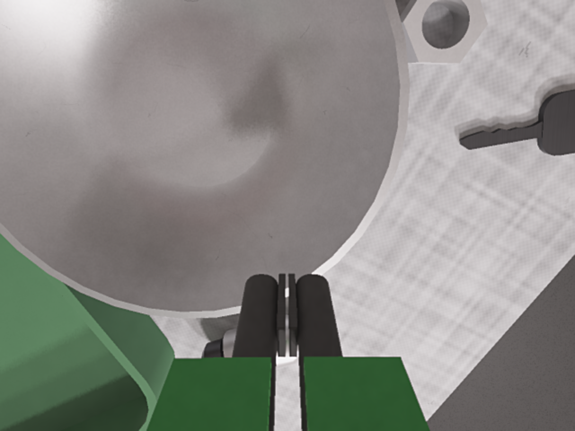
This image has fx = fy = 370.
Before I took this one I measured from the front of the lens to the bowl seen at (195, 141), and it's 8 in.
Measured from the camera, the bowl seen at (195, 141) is 8 in away.
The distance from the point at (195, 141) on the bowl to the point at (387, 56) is 4 in.
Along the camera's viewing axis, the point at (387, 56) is 6 in out.
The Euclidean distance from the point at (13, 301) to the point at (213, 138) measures 7 in.
